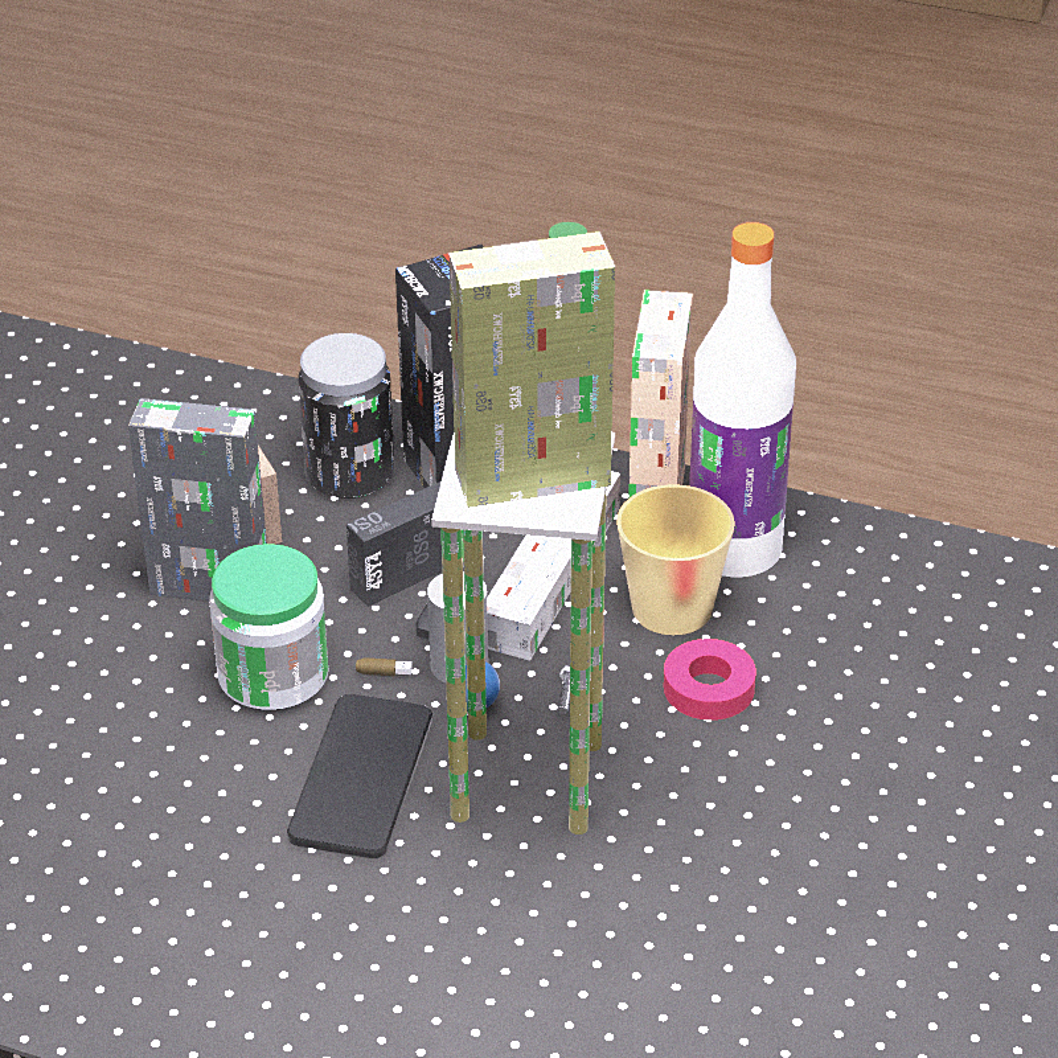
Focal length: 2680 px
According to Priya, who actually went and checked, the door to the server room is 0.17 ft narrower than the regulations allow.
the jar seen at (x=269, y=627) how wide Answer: 0.3 ft
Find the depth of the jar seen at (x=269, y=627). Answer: 6.5 ft
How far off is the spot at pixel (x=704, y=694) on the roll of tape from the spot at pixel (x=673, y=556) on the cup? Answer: 0.5 ft
